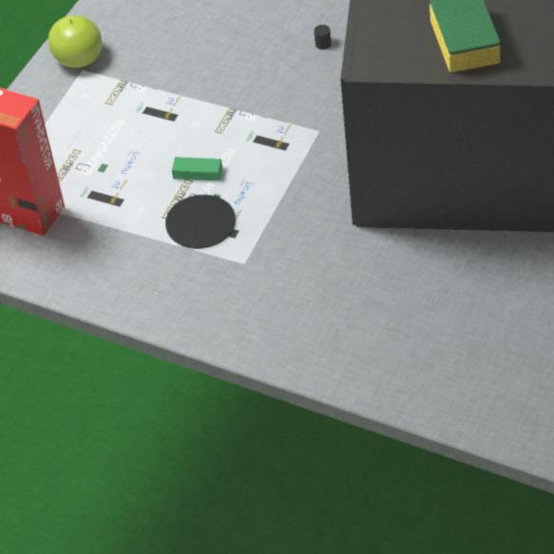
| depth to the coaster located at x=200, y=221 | 2.76 m. |
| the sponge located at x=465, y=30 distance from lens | 2.54 m. |
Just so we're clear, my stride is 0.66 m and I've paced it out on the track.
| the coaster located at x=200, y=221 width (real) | 0.1 m. |
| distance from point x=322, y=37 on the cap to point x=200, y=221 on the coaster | 0.38 m. |
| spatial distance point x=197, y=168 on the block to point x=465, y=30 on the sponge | 0.49 m. |
